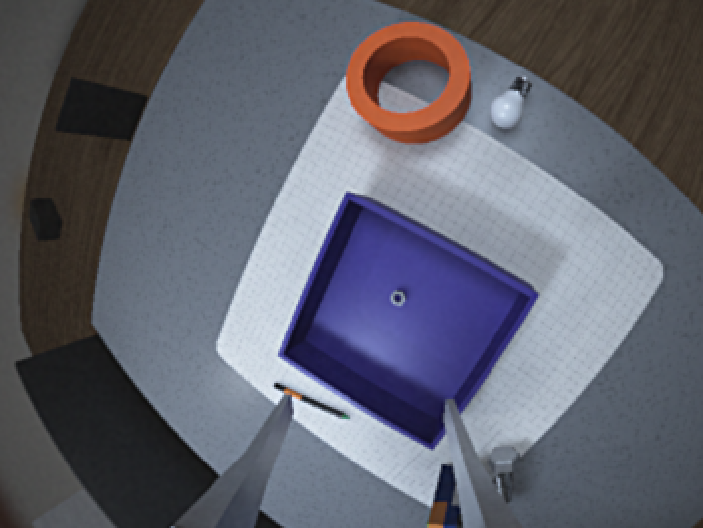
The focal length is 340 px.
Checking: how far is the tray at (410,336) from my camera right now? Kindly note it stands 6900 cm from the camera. I think there's been a mix-up: it looks like 32.6 cm, not 6900 cm.
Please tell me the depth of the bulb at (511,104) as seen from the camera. About 24.1 cm.
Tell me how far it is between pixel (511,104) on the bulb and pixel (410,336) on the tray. About 23.7 cm.
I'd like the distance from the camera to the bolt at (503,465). About 27.5 cm.
